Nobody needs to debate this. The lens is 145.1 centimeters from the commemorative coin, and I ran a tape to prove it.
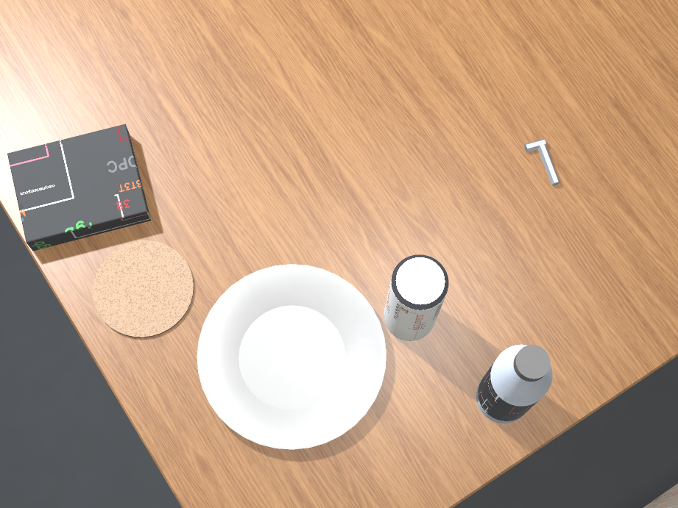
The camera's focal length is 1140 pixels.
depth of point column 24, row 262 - 216.6 centimeters.
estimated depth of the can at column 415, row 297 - 103.8 centimeters.
